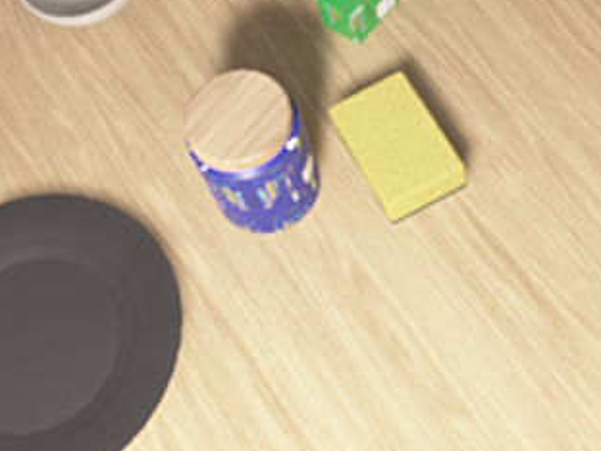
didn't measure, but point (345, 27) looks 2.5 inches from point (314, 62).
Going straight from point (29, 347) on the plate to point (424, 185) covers 13.6 inches.
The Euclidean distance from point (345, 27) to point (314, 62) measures 1.6 inches.
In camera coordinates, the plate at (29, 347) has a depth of 40.2 inches.
